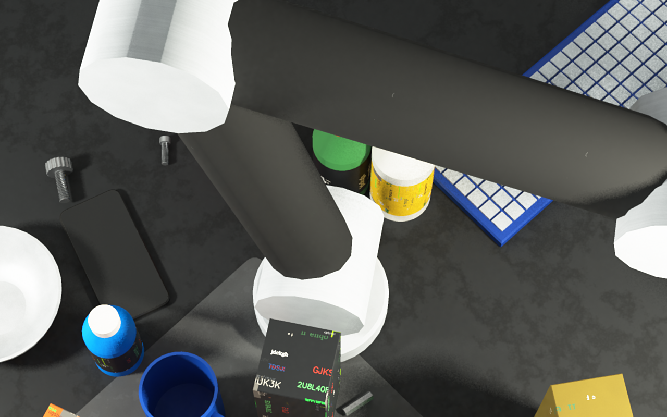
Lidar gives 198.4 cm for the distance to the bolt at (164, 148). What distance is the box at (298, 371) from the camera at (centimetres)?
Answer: 163.4
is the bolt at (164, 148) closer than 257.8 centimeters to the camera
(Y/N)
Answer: Y
